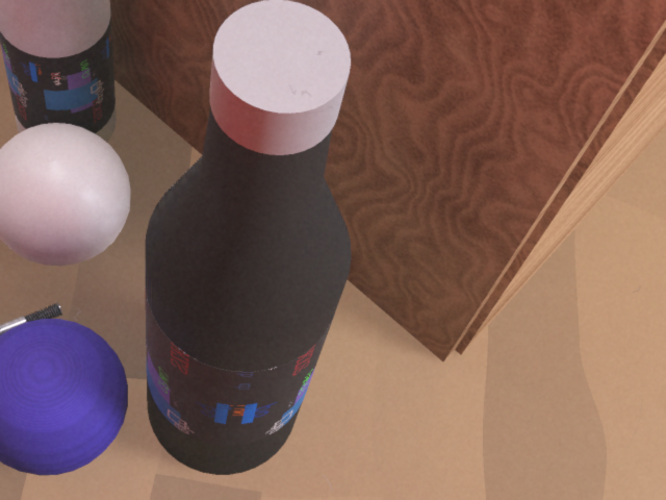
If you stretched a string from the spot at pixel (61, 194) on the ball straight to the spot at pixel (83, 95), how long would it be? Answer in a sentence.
My estimate is 5cm.
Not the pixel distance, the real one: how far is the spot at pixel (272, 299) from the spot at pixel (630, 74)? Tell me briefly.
Close to 11cm.
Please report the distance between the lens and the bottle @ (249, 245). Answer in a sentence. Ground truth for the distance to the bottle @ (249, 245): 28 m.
That 28 m doesn't fit this picture. I'd estimate 28cm.
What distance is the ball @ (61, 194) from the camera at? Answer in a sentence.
The camera is 42cm from the ball @ (61, 194).
